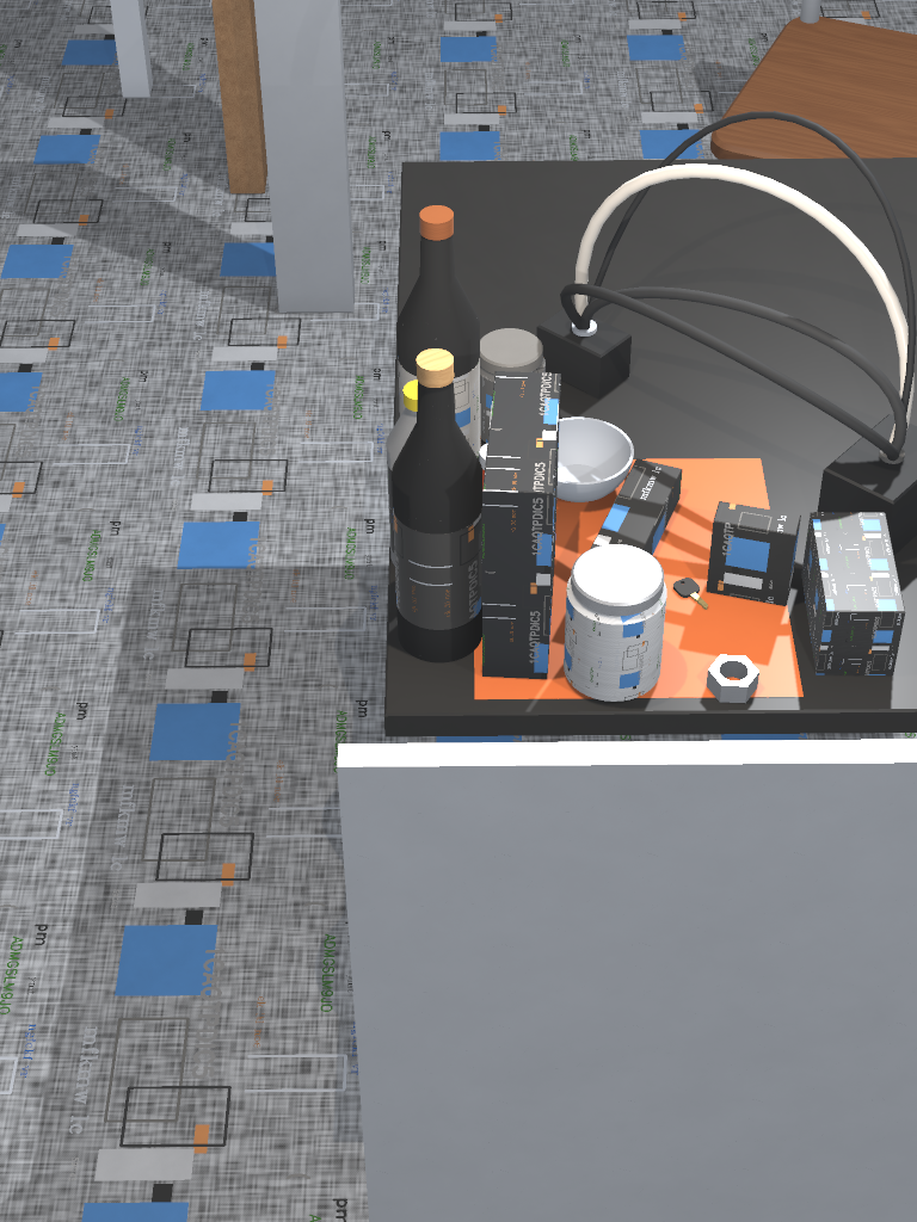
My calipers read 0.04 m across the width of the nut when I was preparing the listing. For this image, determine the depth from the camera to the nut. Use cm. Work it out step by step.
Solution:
Physical span ≈ 4.0 cm (given)
Edges: (707, 679), (757, 679)
Span in the image = 757 - 707 = 50 px
Focal length ≈ 2040 px
Distance from the camera = focal length × physical span / span in the image = 2040 × 4.0 / 50 = 163.2 cm
